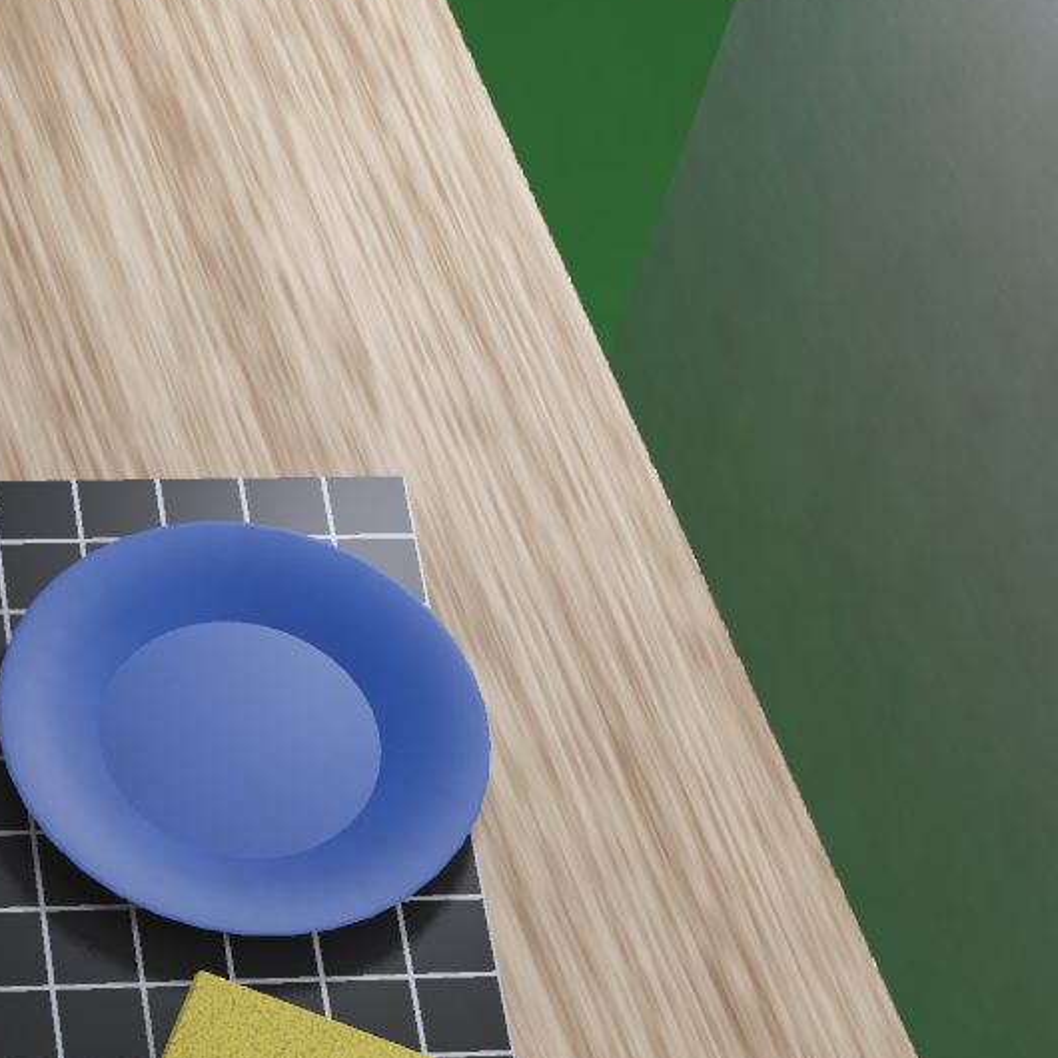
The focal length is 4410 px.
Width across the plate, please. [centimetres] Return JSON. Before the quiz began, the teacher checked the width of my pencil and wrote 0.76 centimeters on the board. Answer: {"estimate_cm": 23}
